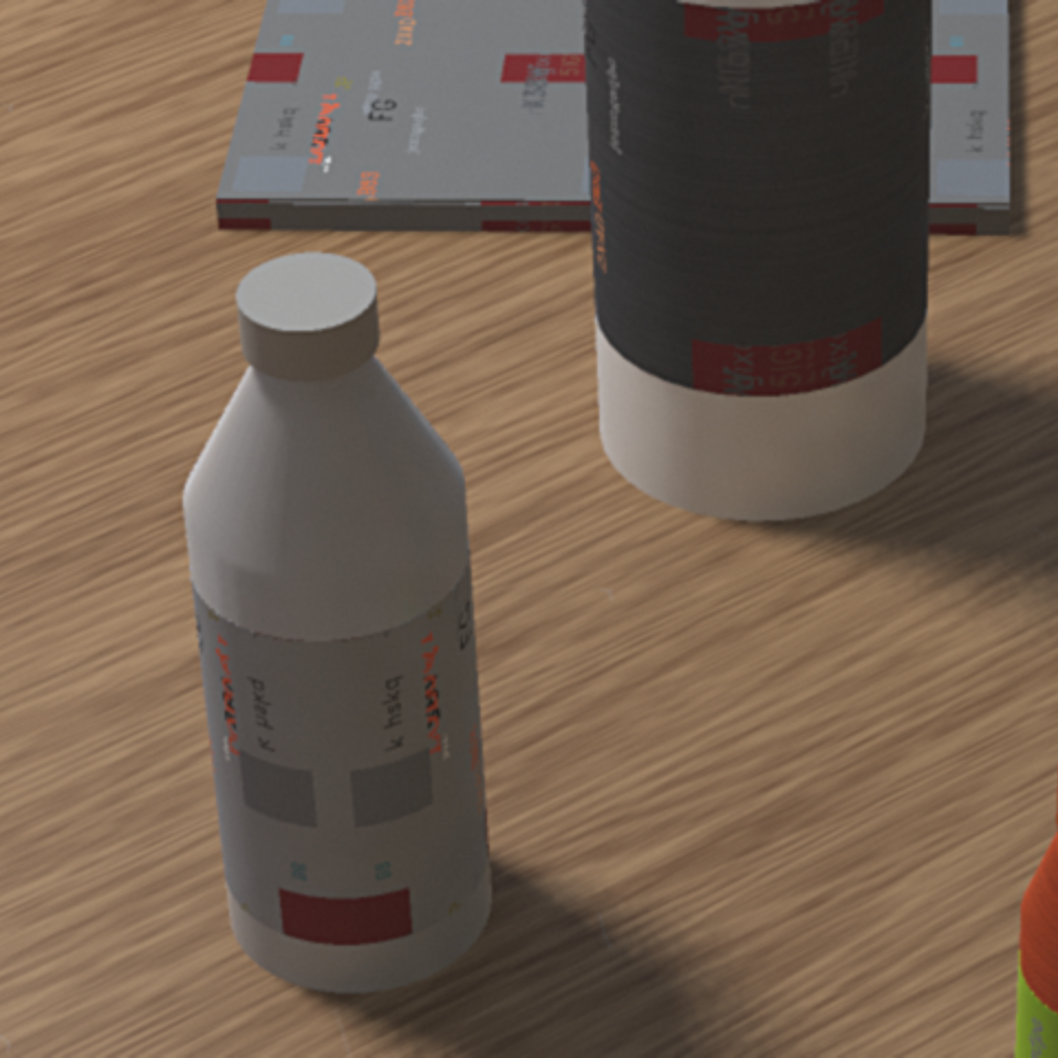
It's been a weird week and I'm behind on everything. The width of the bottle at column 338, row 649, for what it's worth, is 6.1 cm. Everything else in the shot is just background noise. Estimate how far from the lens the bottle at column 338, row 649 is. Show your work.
Actual size ≈ 6.1 cm (from the question)
Endpoints: (199, 637), (473, 607)
Size in pixels = √((473 − 199)² + (637 − 607)²) = 276 px
Focal length ≈ 4310 px
Distance = focal length × actual size ÷ size in pixels = 4310 × 6.1 ÷ 276 = 95.3 cm
